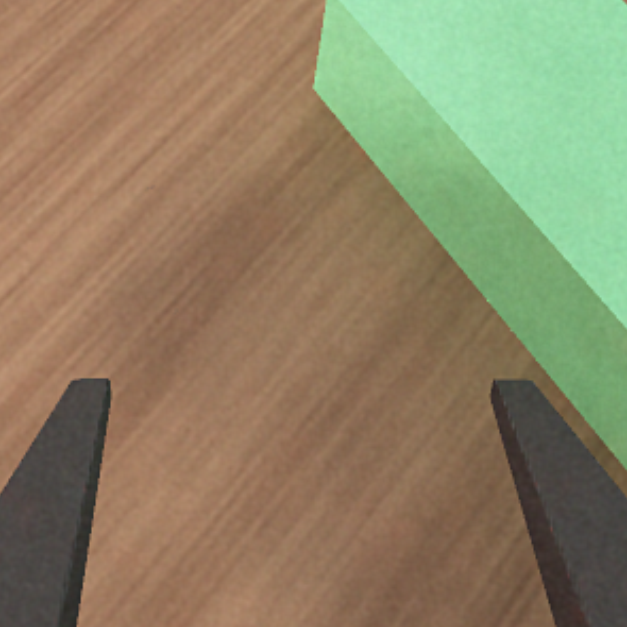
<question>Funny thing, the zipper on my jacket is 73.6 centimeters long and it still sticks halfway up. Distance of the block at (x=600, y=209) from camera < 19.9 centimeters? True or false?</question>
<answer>True</answer>
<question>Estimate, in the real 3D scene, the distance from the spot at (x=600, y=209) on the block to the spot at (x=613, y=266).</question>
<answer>~1.1 centimeters</answer>
